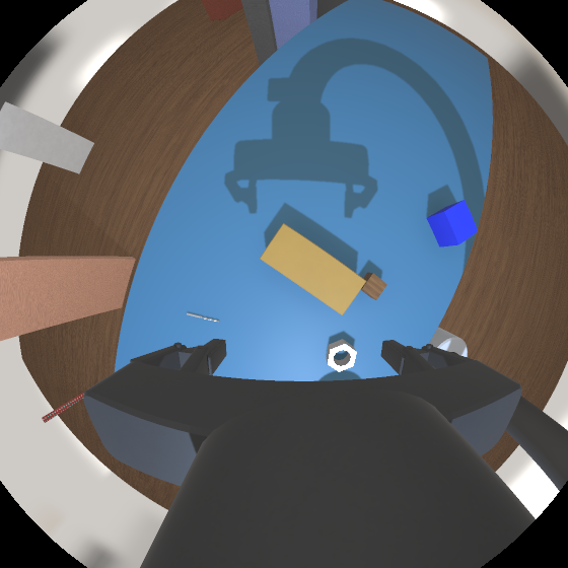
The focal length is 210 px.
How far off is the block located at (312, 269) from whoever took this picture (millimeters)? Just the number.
240
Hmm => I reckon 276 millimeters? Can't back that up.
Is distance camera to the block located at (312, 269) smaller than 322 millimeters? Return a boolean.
True
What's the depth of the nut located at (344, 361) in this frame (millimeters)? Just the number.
290
